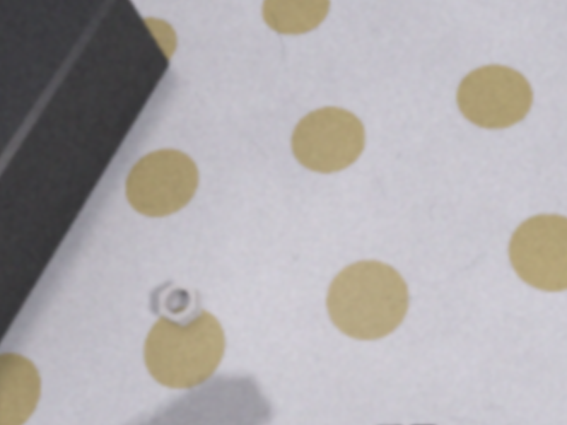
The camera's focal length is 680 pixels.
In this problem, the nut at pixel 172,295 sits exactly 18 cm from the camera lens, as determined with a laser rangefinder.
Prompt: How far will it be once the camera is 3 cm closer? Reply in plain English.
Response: That comes to 15 cm.

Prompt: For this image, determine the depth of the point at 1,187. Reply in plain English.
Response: The camera is 16.9 cm from the point at 1,187.

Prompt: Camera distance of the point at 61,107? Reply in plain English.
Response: Depth: 17.8 cm.

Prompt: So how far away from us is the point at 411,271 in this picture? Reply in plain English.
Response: That's 17.1 cm.

